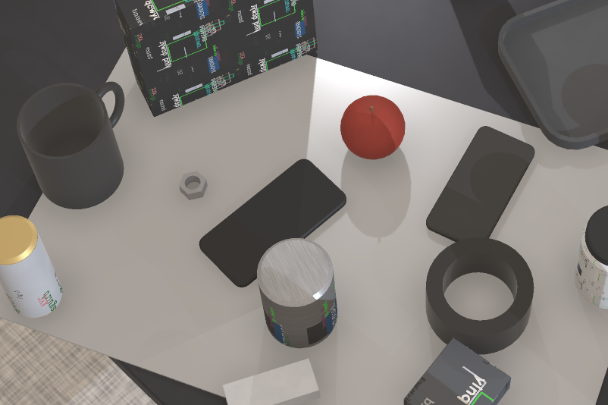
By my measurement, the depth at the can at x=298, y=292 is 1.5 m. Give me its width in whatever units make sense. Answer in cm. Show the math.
Distance ≈ 150.0 cm (your figure)
Edge pixels: (261, 300), (334, 285)
Apparent span = √((334 - 261)² + (300 - 285)²) = 75 px
Focal length ≈ 1550 px
Real span = distance · apparent span / focal length = 150.0 · 75 / 1550 = 7.3 cm
